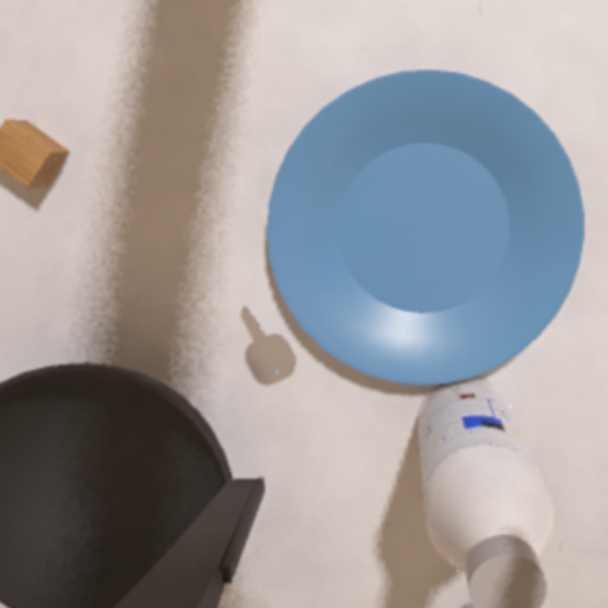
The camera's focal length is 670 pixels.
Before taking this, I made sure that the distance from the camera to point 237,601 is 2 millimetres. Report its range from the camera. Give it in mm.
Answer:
2 millimetres can't be right. It looks like about 458 millimetres.
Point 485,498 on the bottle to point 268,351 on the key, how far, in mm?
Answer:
170 millimetres.
